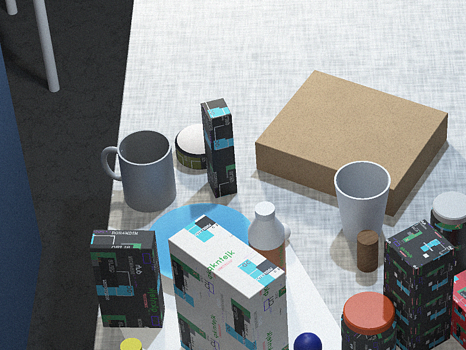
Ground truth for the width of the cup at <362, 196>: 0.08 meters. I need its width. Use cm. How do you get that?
True size ≈ 8.0 cm (as stated)
No estimate is needed, so the answer is 8.0 cm.
